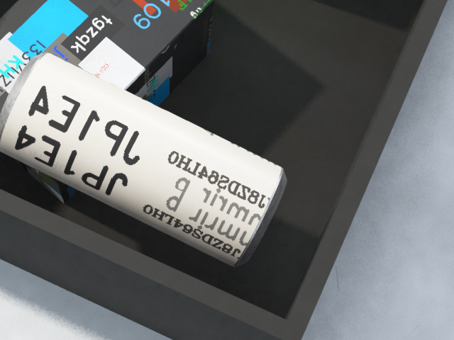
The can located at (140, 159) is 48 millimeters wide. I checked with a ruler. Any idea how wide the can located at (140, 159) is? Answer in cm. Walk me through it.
Real size ≈ 4.8 cm (given)
So the width is 4.8 cm.
